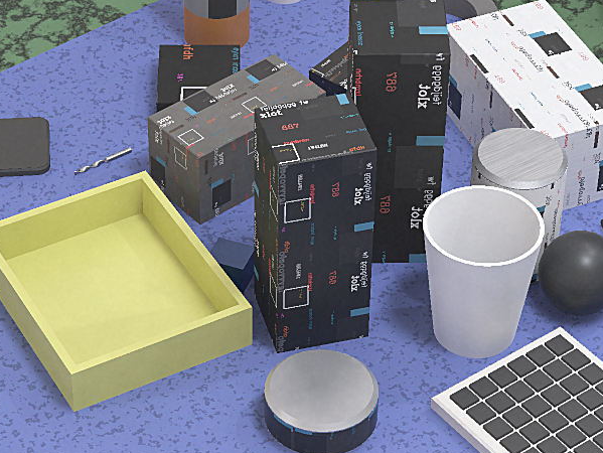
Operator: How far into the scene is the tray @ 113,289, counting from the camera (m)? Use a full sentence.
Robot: Seen from the camera, the tray @ 113,289 lies at a depth of 1.8 m.
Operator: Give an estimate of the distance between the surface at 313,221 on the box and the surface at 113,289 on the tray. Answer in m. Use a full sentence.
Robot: A string stretched from the surface at 313,221 on the box to the surface at 113,289 on the tray would measure 0.21 m.
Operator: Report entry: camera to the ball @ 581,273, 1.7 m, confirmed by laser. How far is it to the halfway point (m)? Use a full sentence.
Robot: Going by the figure you gave, it's 0.85 m.
